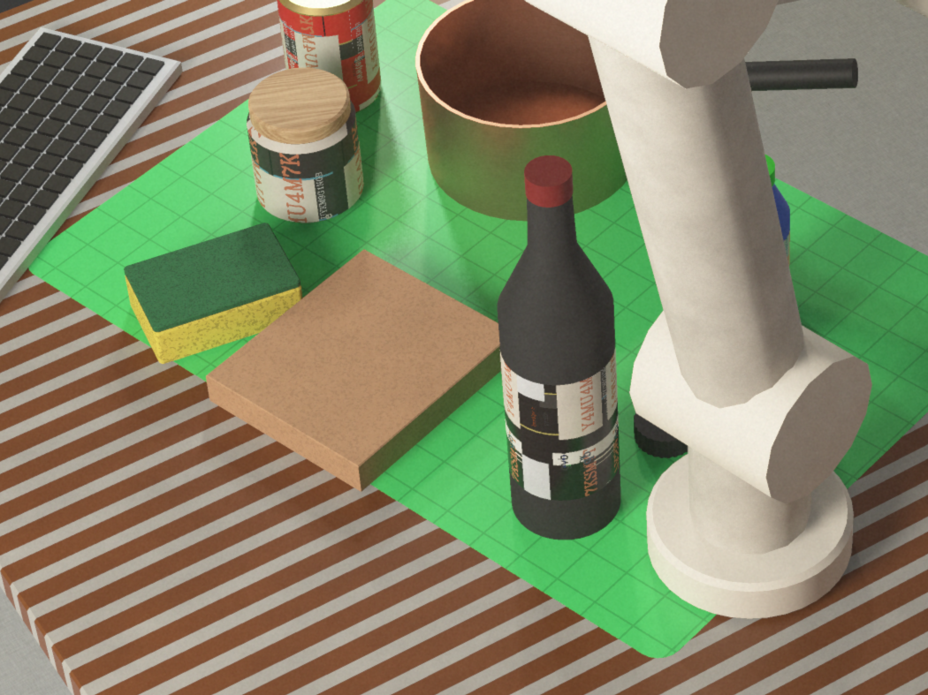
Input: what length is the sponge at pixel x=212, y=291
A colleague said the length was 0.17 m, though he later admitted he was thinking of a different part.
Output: 0.12 m.
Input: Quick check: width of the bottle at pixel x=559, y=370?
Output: 0.07 m.
